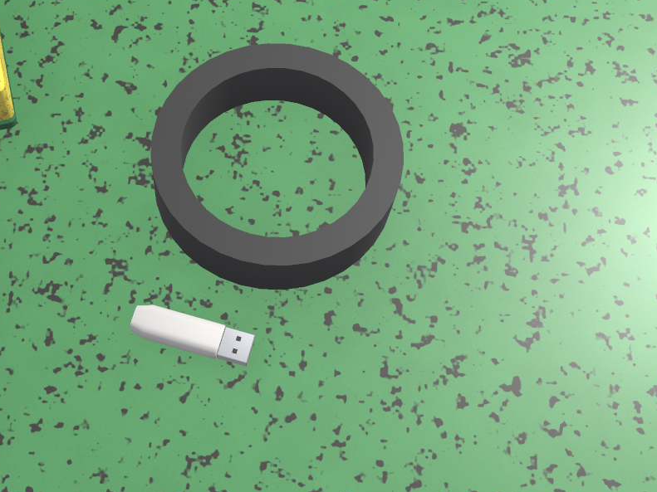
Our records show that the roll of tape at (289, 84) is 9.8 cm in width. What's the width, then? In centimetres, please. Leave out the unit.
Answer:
9.8
